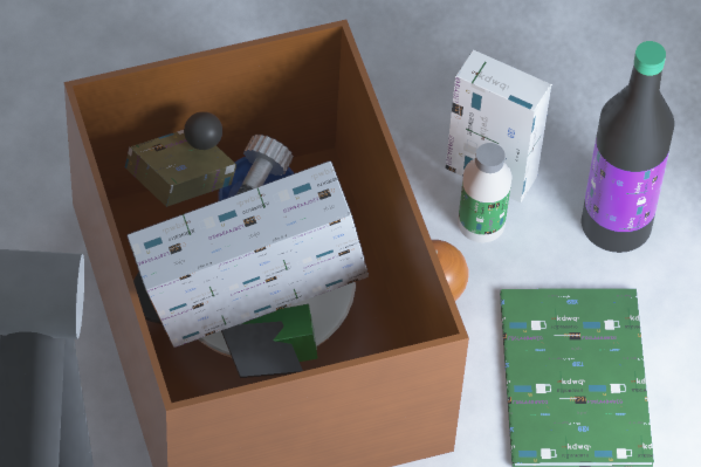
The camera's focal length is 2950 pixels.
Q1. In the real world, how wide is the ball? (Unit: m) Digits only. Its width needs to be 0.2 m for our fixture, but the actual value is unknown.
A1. 0.04

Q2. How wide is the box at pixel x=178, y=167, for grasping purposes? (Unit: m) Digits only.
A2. 0.09

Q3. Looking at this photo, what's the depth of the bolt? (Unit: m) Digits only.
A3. 3.04

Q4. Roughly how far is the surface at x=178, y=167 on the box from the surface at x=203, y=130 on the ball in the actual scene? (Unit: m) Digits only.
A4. 0.05

